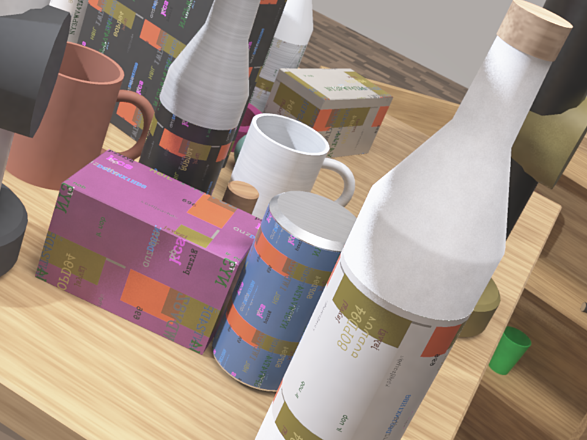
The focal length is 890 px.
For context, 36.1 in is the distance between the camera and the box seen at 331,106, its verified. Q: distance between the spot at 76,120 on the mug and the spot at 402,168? 13 in
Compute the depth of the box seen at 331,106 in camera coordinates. 36.1 in
